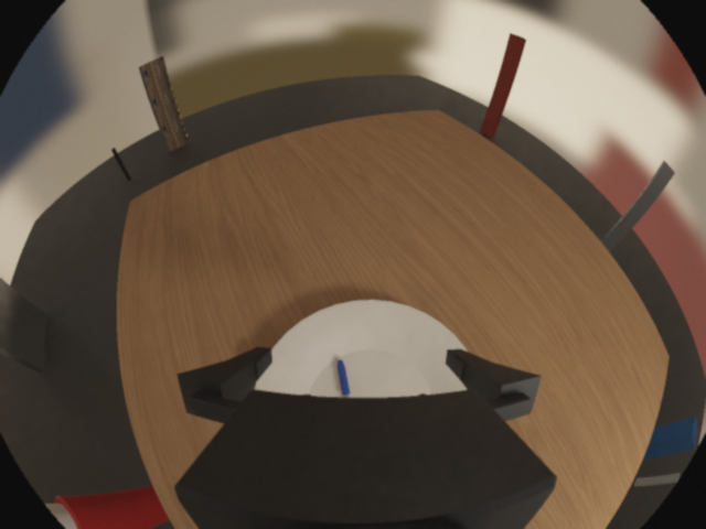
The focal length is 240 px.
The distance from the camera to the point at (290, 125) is 2318 millimetres.
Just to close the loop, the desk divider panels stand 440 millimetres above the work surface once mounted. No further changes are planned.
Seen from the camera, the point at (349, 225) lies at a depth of 317 millimetres.
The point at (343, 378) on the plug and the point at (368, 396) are 29 millimetres apart.
